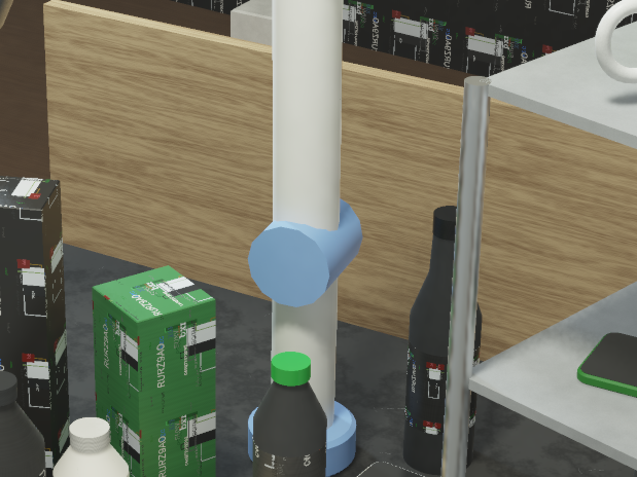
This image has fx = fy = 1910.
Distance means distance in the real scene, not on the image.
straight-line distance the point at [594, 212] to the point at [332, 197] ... 0.41 m
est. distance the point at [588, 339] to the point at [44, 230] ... 0.41 m
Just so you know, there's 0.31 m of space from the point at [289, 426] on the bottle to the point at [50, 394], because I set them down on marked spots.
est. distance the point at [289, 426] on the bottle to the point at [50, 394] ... 0.31 m
